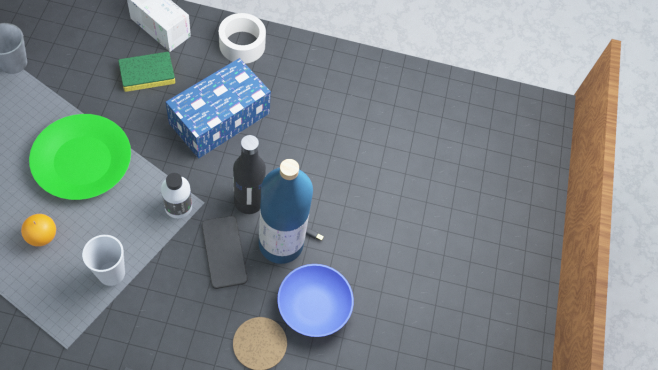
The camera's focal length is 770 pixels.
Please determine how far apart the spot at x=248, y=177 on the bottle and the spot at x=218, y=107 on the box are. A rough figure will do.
approx. 0.2 metres
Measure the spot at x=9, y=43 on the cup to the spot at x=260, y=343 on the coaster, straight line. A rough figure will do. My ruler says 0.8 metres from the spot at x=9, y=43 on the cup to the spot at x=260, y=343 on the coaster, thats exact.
0.8 metres
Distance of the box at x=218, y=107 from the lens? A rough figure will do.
approx. 1.5 metres
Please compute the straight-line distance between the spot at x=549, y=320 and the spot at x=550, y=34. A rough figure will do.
approx. 1.3 metres
